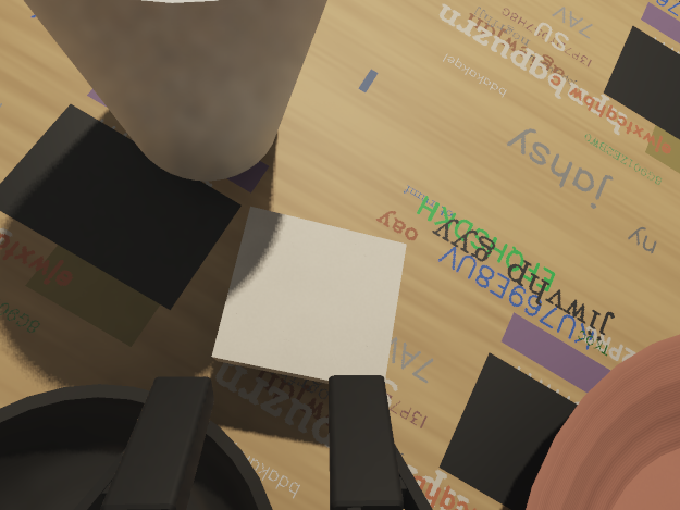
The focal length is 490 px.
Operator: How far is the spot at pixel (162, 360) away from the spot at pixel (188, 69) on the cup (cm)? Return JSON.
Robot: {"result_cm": 9}
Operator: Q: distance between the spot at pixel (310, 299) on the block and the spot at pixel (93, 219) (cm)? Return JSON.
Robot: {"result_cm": 7.6}
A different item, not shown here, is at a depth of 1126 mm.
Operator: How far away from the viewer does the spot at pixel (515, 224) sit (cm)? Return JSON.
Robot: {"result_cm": 18.1}
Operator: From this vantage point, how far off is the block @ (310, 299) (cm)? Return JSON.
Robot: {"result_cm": 13.2}
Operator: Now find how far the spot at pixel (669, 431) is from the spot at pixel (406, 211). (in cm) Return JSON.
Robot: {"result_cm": 11.3}
